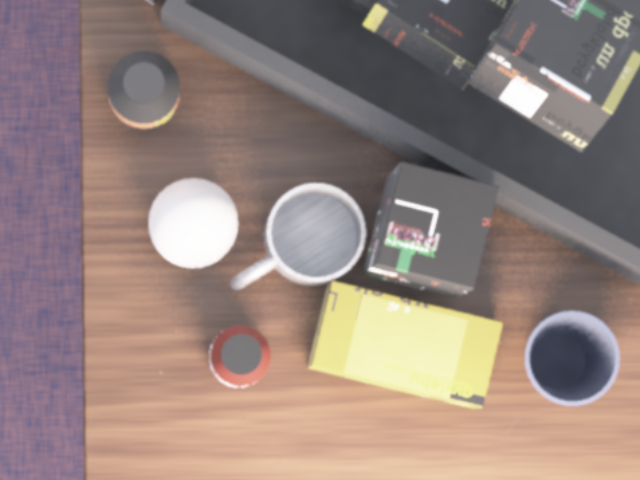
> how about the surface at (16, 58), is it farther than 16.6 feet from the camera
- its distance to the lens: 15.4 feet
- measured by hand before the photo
no
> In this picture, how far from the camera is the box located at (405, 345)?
approximately 12 feet
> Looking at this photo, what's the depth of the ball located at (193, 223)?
approximately 12.1 feet
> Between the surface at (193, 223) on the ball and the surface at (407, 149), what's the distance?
approximately 0.7 feet
